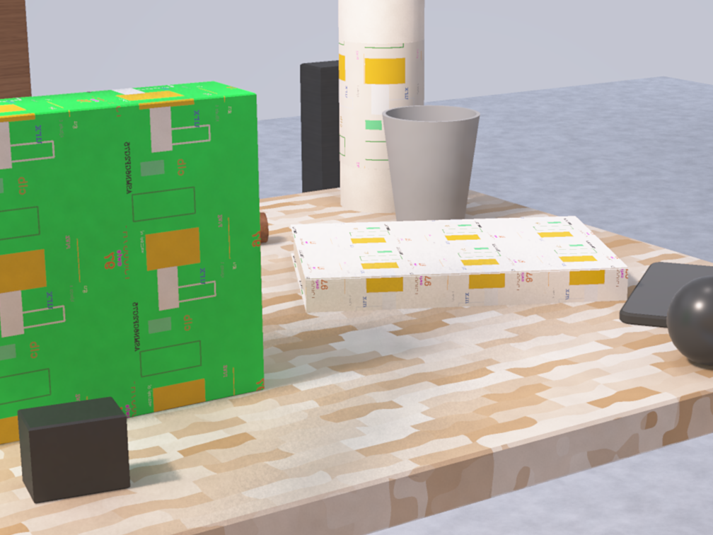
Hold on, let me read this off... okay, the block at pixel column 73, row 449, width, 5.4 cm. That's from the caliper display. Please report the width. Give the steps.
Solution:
True size: about 5.4 cm (as stated)
So the width is 5.4 cm.
